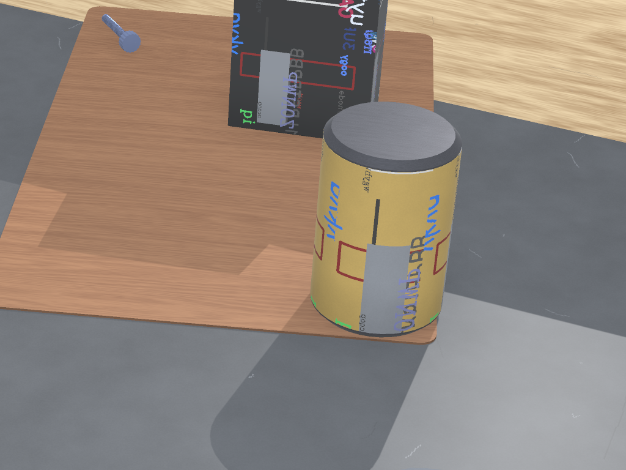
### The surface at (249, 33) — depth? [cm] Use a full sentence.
The range from the camera to the surface at (249, 33) is 115.9 centimetres.

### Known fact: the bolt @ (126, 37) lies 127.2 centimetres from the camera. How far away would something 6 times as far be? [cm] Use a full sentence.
That would be 763.2 centimetres.

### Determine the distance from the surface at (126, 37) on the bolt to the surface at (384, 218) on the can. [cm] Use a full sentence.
The 3D distance between the surface at (126, 37) on the bolt and the surface at (384, 218) on the can comes to 38.2 centimetres.

